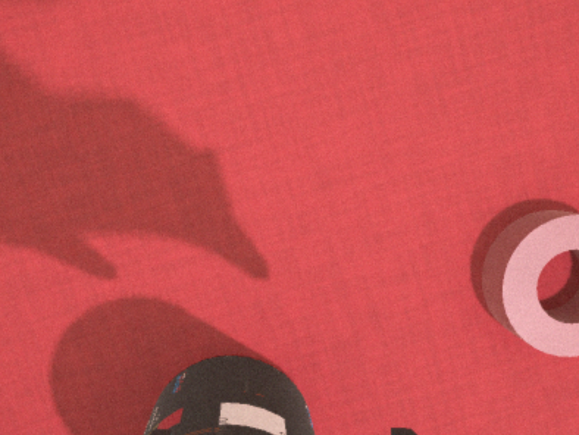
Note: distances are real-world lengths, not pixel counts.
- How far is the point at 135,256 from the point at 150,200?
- 2.6 cm.
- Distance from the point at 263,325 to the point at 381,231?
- 6.8 cm.
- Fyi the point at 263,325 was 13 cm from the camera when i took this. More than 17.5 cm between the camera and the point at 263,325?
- Nope.
